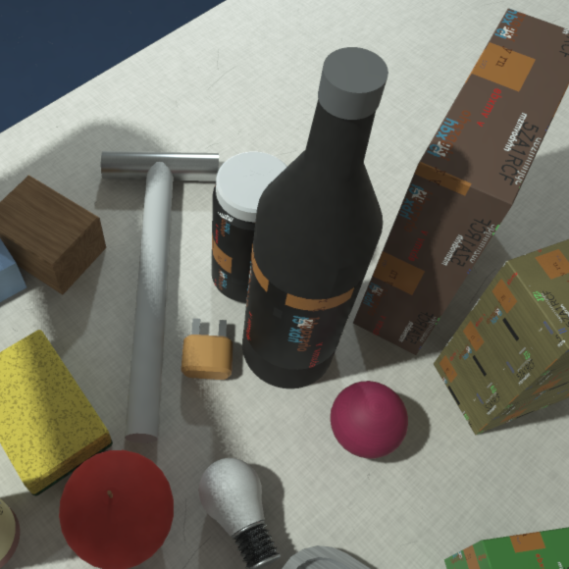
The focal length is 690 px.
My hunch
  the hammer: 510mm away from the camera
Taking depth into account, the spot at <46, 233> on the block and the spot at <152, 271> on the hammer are 93mm apart.
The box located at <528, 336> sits 432mm from the camera.
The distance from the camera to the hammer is 583mm.
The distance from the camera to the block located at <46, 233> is 574mm.
